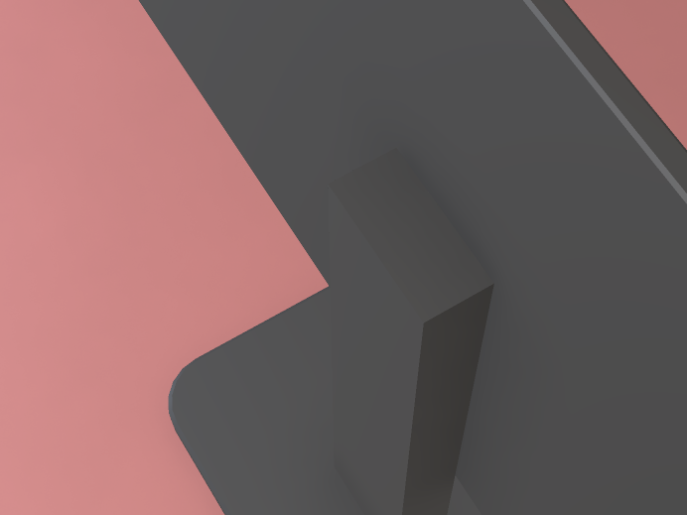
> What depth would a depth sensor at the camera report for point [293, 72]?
54.3 centimeters
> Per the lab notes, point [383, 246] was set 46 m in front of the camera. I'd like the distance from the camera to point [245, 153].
67.8 centimeters
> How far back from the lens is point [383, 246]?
That 46 m doesn't fit this picture. I'd estimate 45.7 centimeters.
